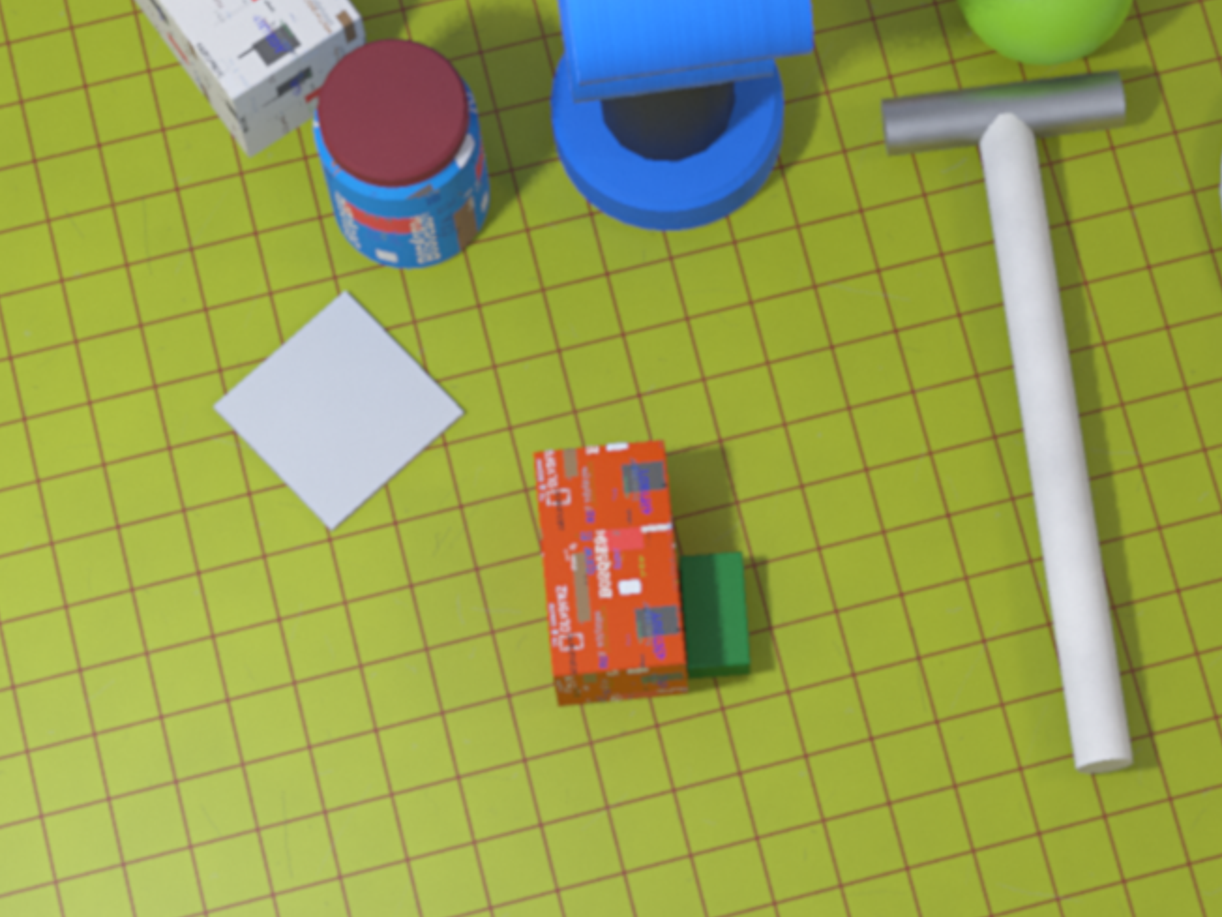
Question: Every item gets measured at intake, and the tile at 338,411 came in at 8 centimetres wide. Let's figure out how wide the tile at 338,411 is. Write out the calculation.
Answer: True span = 8.0 cm, as given
No estimate is needed, so the answer is 8.0 cm.
